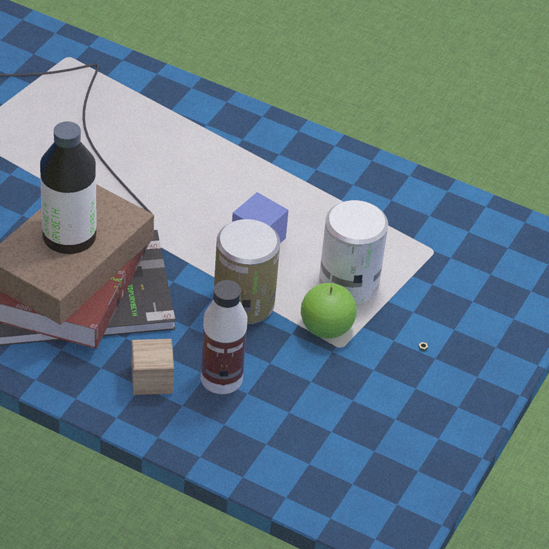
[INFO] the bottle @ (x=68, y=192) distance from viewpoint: 6.8 ft
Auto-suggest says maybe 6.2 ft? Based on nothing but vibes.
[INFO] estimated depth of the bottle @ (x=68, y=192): 6.8 ft
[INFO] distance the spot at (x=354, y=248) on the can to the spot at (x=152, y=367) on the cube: 0.9 ft
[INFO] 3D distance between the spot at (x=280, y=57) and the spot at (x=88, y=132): 4.5 ft
